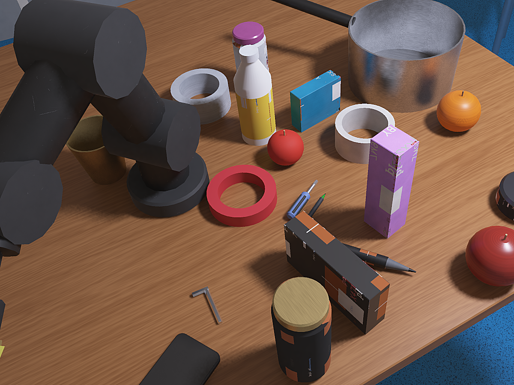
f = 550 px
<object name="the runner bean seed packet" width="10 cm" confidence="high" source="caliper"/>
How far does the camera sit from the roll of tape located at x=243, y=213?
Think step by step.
Physical size ≈ 10.9 cm
Endpoints: (208, 204), (276, 187)
Apparent size = √((276 − 208)² + (204 − 187)²) = 70 px
Distance from the camera = focal length × physical size / apparent size = 550 × 10.9 / 70 = 85.6 cm
